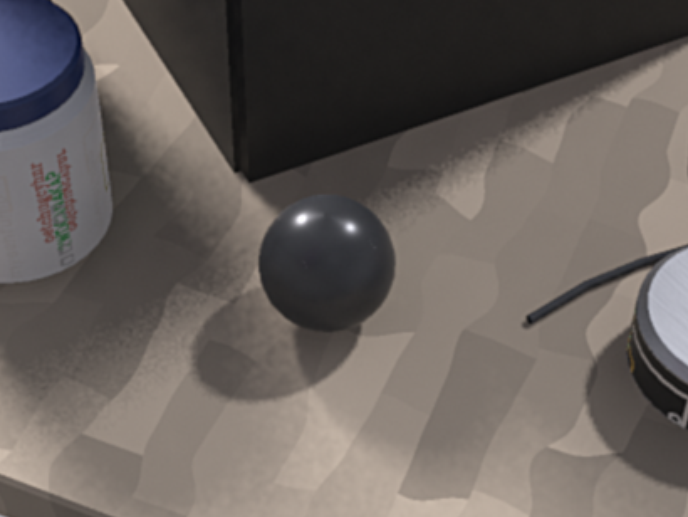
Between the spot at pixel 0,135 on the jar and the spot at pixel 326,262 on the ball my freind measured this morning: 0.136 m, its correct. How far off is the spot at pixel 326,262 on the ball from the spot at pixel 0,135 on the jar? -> 0.136 m.
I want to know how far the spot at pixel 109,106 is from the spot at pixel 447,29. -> Approximately 0.167 m.
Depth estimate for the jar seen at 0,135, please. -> Approximately 0.608 m.
